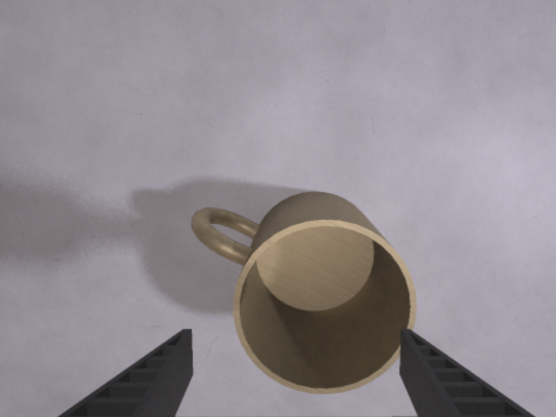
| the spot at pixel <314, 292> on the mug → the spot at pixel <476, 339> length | 12cm |
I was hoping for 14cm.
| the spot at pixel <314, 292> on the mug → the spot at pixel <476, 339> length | 12cm |
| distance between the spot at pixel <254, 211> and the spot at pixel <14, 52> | 19cm |
